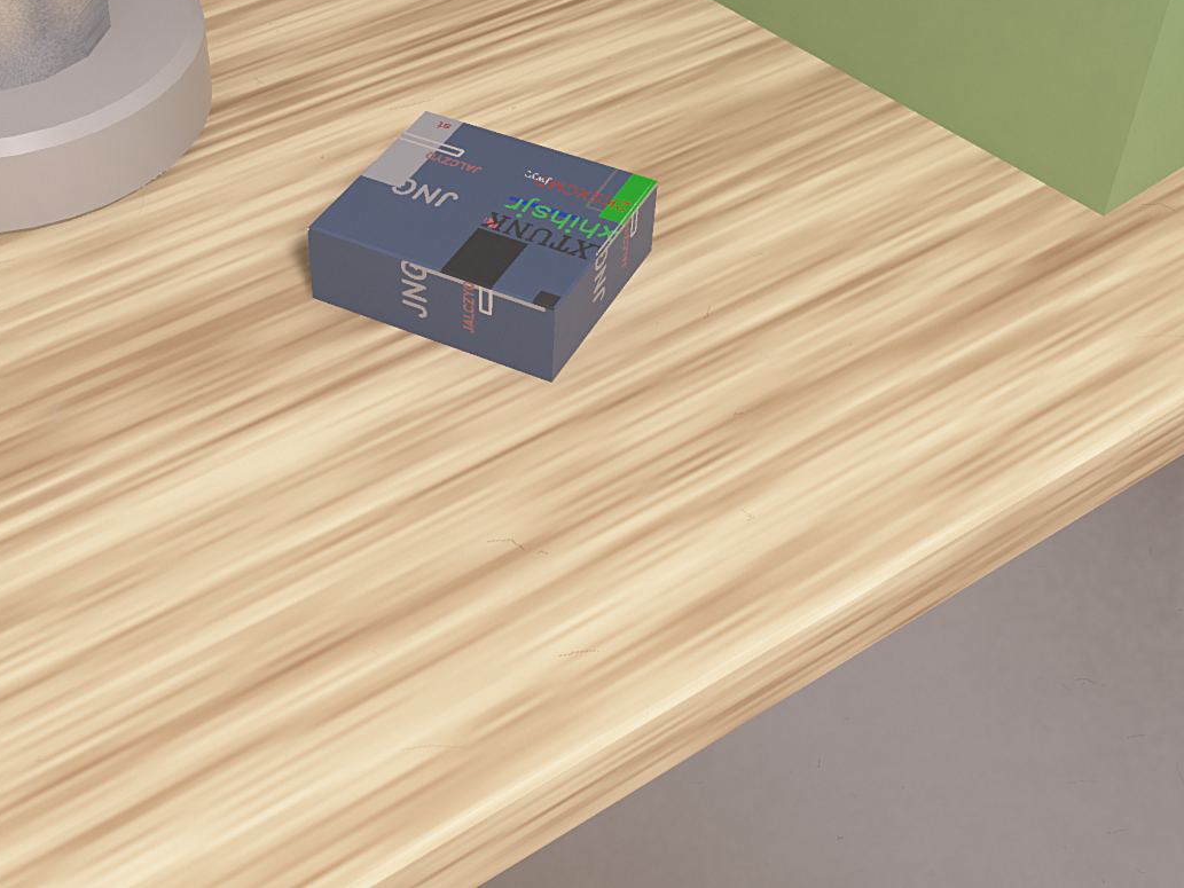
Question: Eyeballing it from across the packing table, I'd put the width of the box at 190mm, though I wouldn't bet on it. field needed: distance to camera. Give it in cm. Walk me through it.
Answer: Real size ≈ 8.6 cm
Endpoints: (346, 190), (623, 288)
Size in the image = √((623 − 346)² + (288 − 190)²) = 294 px
Focal length ≈ 1750 px
Depth = focal length × real size ÷ size in the image = 1750 × 8.6 ÷ 294 = 51.2 cm
